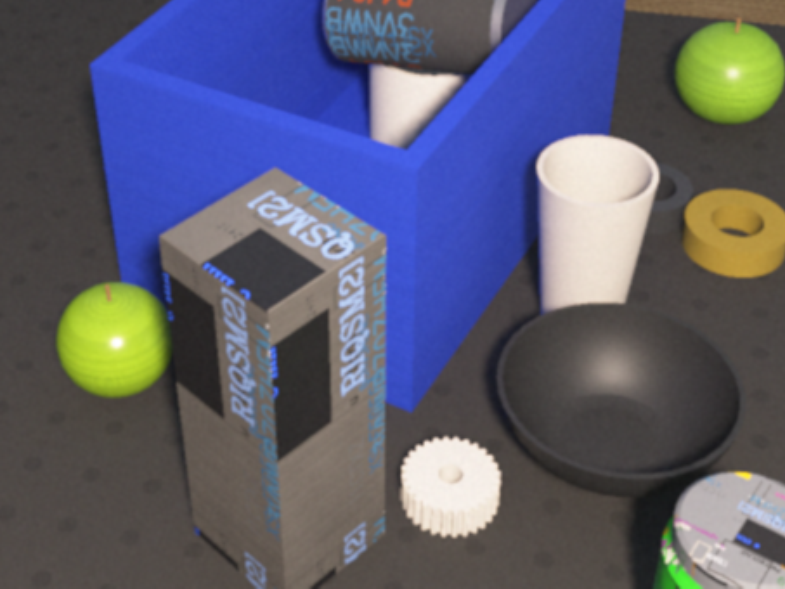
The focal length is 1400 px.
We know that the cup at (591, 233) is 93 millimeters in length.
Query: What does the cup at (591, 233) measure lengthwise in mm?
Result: Using the given value, 93 millimeters.
